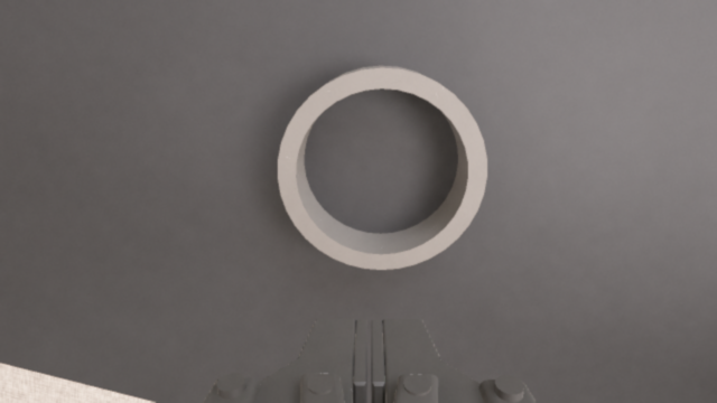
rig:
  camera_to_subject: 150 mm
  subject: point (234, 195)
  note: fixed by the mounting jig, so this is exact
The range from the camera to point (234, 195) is 150 mm.
